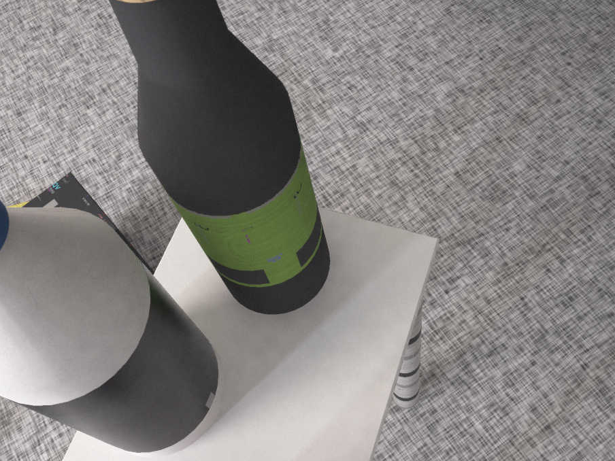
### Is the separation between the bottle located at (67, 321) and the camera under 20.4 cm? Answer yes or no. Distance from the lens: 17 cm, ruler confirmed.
Yes.

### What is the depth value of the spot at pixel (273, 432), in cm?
Roughly 26.5 cm.

